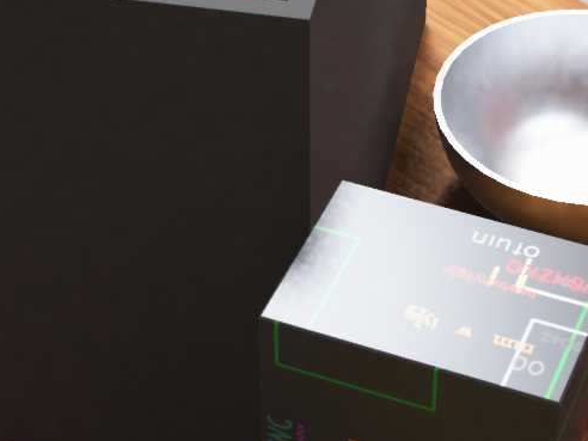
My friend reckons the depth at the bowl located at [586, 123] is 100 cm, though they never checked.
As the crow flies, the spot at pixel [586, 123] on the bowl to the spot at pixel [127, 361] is 27.5 cm.
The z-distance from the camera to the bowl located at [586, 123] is 88.4 cm.
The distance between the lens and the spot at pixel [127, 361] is 71.1 cm.
